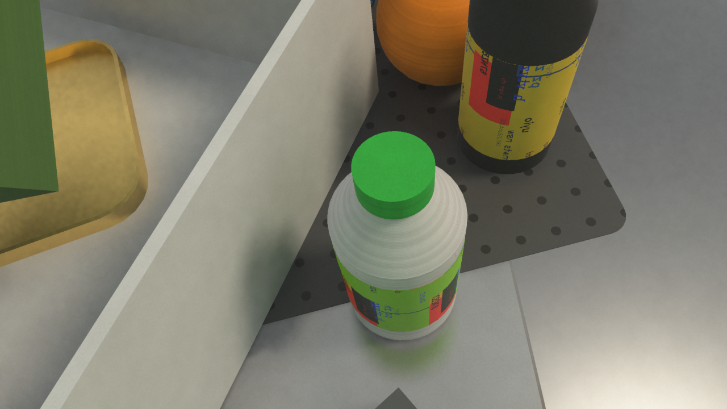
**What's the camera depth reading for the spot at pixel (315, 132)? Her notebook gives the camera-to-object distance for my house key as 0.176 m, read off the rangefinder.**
0.293 m

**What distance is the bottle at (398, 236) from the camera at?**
0.212 m

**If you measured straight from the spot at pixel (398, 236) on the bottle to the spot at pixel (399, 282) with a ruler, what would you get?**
0.021 m

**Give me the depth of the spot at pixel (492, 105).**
0.288 m

